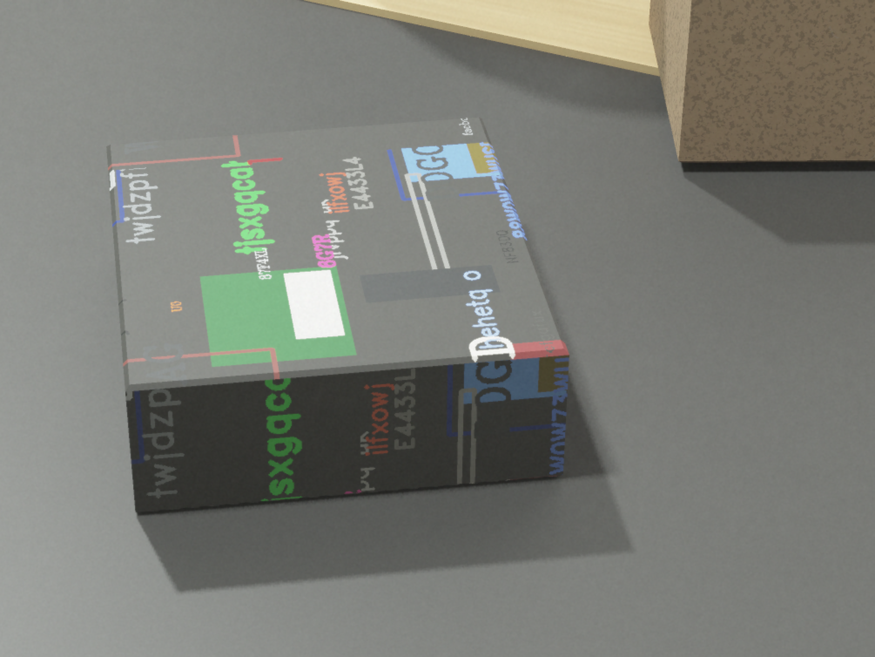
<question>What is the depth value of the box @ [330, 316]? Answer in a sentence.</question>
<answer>It's roughly 15.1 inches from the lens.</answer>
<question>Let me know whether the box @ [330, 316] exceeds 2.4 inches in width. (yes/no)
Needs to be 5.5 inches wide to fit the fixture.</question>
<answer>Yes</answer>
